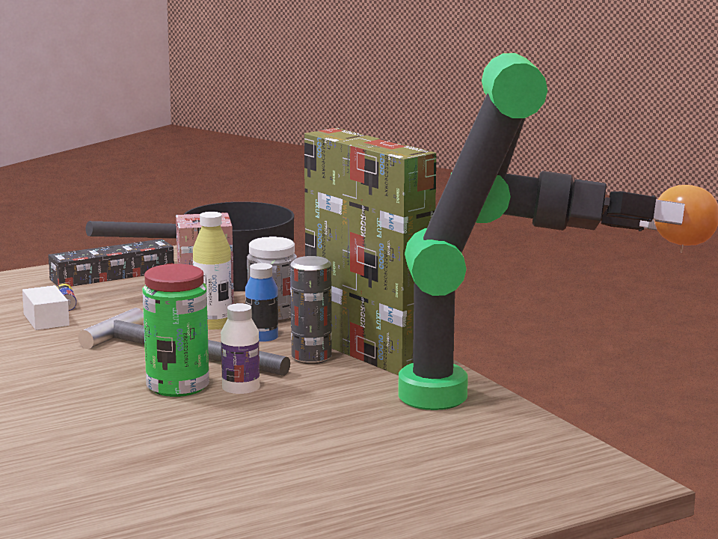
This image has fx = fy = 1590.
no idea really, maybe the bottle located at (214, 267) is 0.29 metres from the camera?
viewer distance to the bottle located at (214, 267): 2.18 metres
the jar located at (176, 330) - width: 0.08 metres
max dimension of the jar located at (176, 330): 0.16 metres
